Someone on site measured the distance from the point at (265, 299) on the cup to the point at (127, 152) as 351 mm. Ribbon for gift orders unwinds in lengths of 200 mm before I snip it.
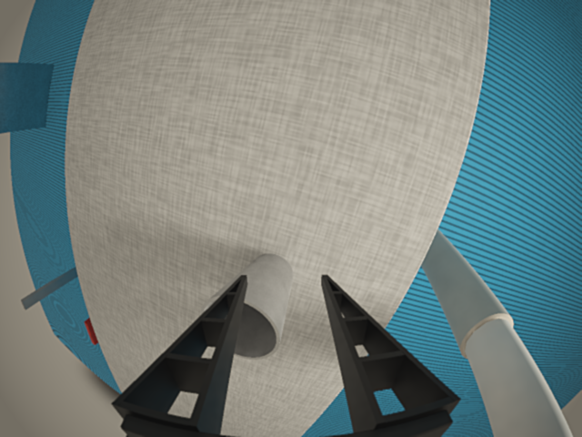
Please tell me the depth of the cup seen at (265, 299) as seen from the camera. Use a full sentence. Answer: The distance from the camera to the cup seen at (265, 299) is 247 mm.
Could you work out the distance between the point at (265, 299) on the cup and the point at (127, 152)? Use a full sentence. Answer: The segment joining the point at (265, 299) on the cup and the point at (127, 152) has a length of 351 mm.
